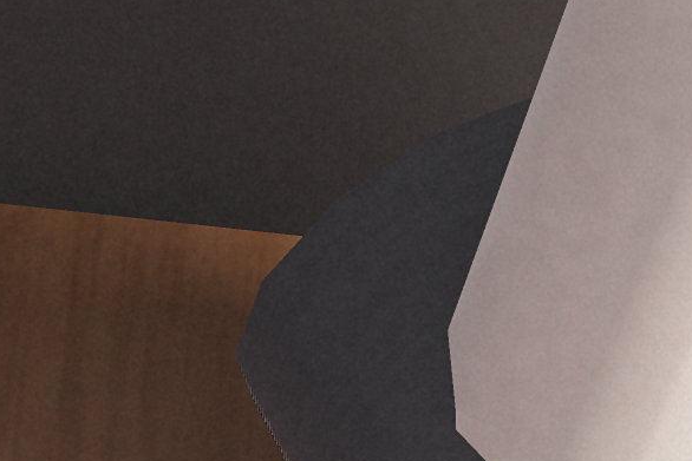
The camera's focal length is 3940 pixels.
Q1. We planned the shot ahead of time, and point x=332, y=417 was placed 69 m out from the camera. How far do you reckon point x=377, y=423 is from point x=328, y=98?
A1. It's about 14 centimeters.

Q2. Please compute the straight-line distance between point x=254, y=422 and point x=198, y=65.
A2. 8 centimeters

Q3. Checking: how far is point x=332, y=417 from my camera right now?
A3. It looks closer to 69 centimeters, so I'd double-check that 69 m.

